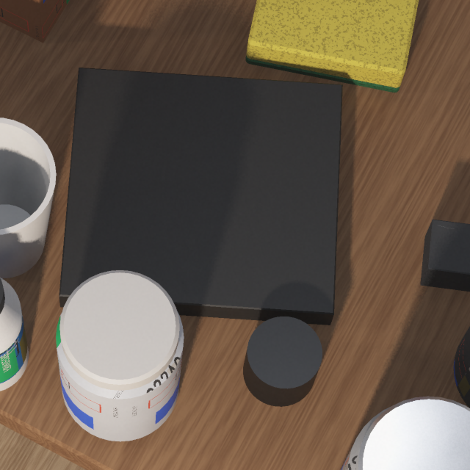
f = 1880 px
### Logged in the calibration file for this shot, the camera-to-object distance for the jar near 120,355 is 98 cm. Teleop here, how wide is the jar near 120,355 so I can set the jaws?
6.6 cm

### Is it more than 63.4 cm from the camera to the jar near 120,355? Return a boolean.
True

